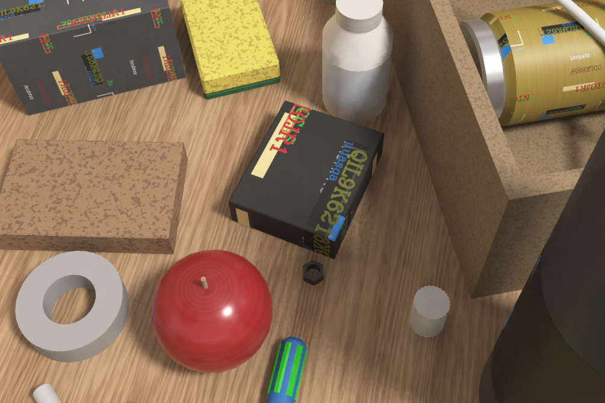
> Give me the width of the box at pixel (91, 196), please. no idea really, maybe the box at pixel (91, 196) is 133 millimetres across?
approx. 76 millimetres
